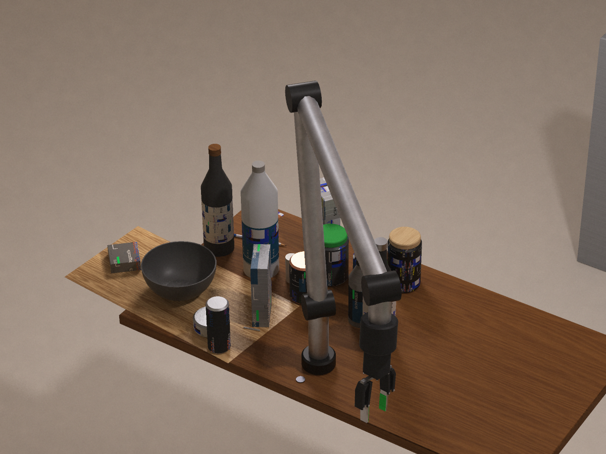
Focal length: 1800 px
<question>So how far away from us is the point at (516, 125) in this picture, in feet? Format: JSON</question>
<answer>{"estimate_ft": 21.3}</answer>
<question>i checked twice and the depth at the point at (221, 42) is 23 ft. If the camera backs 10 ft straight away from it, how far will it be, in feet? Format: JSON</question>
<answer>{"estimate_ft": 33}</answer>
